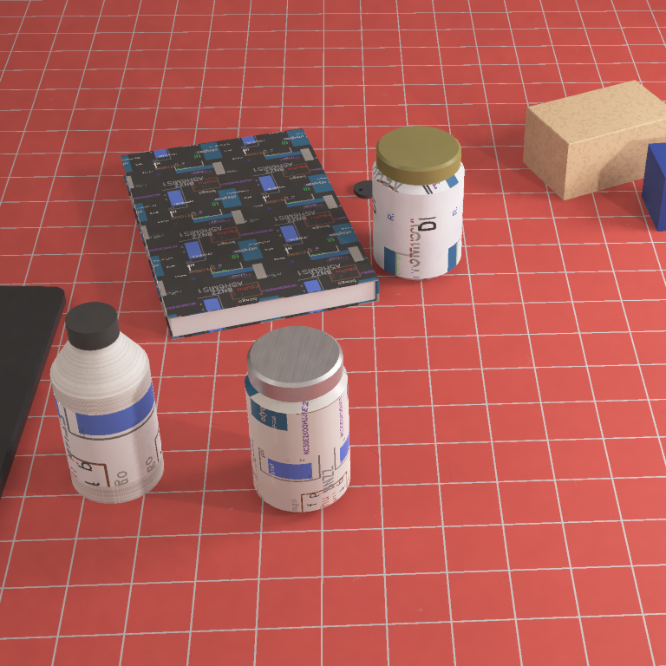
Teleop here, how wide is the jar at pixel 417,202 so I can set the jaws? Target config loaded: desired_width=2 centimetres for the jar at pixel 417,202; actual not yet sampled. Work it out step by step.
Depth ≈ 102.6 cm
Edge pixels: (373, 202), (462, 202)
Apparent size = 462 − 373 = 89 px
Focal length ≈ 1380 px
Actual size = depth × apparent size / focal length = 102.6 × 89 / 1380 = 6.6 cm
